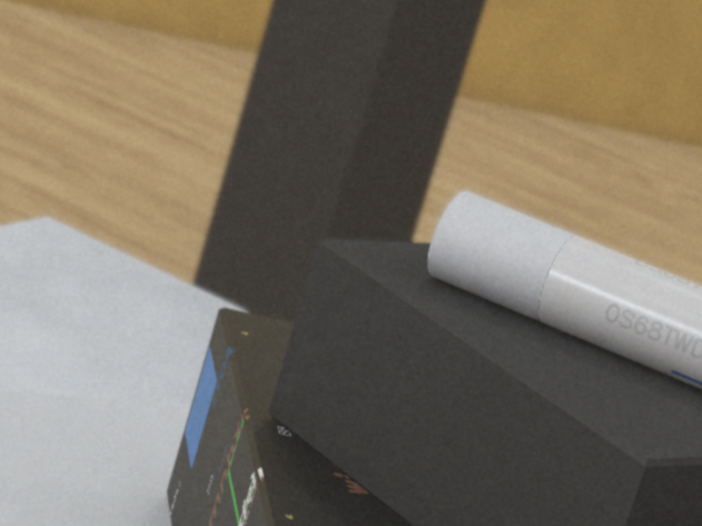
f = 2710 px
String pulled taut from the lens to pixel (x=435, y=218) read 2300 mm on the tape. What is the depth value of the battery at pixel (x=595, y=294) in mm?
299 mm
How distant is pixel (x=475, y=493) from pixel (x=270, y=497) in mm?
23 mm
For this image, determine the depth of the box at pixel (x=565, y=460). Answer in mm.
283 mm
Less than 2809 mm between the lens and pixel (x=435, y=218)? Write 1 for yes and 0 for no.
1
